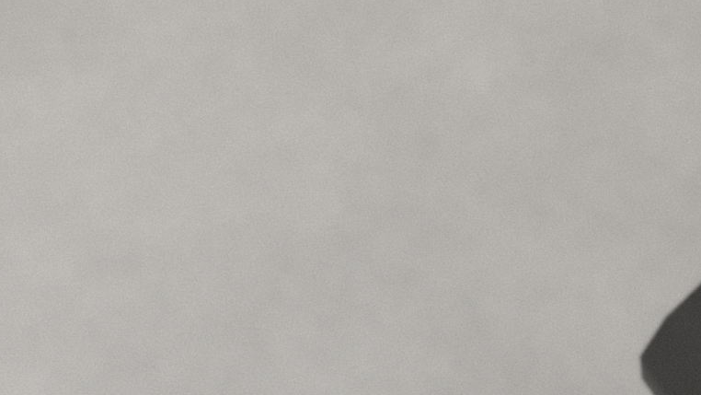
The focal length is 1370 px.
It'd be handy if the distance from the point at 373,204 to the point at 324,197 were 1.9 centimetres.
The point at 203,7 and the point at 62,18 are 6.6 centimetres apart.
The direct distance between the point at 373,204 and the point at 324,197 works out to 2.1 centimetres.
